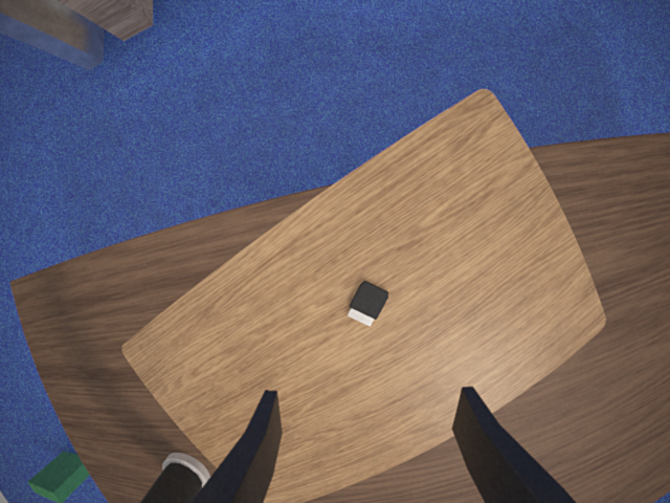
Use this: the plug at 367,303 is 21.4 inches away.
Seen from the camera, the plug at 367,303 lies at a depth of 21.4 inches.
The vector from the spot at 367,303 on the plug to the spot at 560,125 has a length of 56.9 inches.
